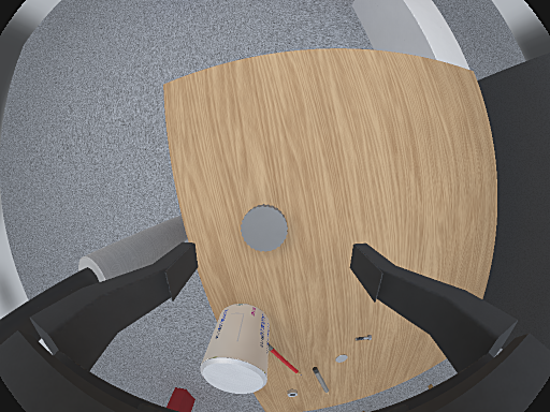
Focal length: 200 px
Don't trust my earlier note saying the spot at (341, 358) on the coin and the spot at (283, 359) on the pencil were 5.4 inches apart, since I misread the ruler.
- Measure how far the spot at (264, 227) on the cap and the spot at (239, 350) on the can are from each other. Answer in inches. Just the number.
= 5.4
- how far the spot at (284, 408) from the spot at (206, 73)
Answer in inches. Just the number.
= 26.5
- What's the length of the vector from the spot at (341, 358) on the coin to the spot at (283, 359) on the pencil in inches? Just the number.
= 4.2
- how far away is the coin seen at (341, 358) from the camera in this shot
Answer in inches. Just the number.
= 10.8
